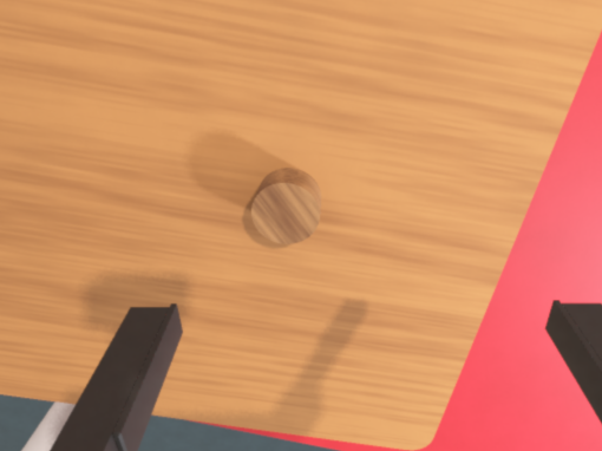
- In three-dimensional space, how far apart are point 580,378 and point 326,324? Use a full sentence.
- Between point 580,378 and point 326,324, the distance is 195mm.
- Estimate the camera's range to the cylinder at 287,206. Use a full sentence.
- The cylinder at 287,206 sits 236mm from the camera.
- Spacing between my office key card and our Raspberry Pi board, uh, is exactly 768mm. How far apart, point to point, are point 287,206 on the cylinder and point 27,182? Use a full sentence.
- Taking depth into account, point 287,206 on the cylinder and point 27,182 are 151mm apart.
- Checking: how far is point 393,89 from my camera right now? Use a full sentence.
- Point 393,89 is at a depth of 224mm.
